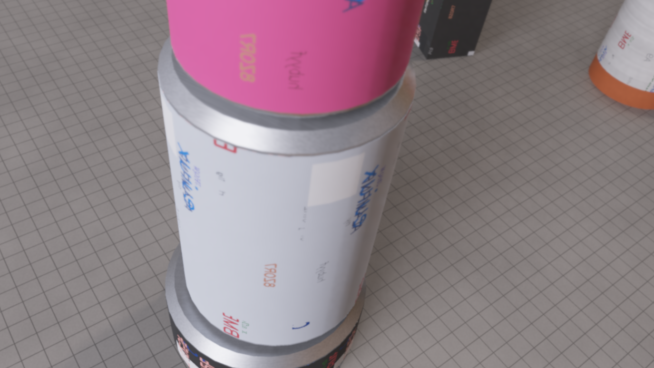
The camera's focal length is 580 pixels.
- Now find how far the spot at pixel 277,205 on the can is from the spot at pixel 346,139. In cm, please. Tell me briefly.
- 2.8 centimetres
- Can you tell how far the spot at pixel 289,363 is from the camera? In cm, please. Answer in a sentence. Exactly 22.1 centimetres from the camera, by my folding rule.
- That's 22.1 centimetres.
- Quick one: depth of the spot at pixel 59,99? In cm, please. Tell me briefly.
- 35.4 centimetres.
